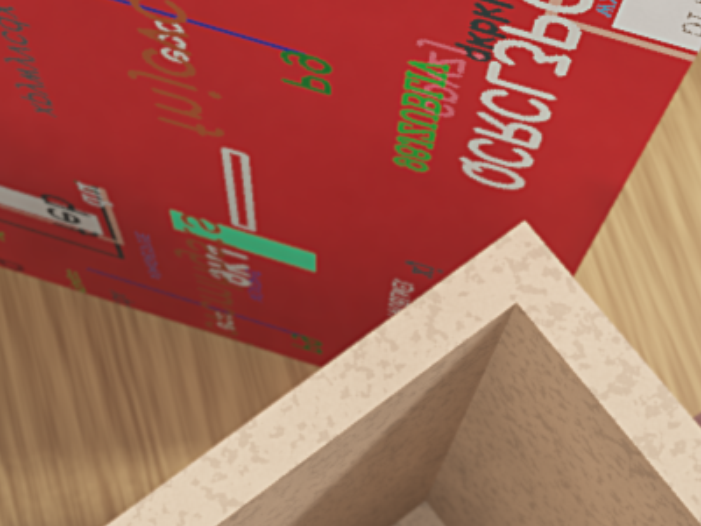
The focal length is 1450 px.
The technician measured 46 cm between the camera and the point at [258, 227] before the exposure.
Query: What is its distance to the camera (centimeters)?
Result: 46 cm
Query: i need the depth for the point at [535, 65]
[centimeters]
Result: 30.7 cm
